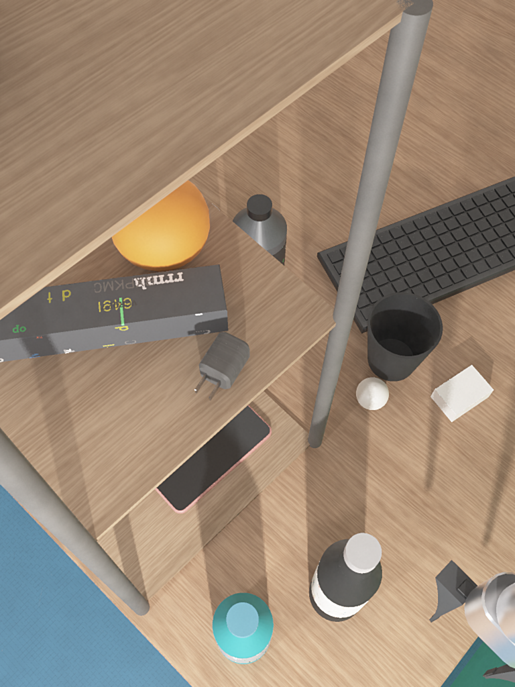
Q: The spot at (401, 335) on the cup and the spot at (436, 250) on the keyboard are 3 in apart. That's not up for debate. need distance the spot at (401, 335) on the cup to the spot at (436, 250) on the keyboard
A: 3 in
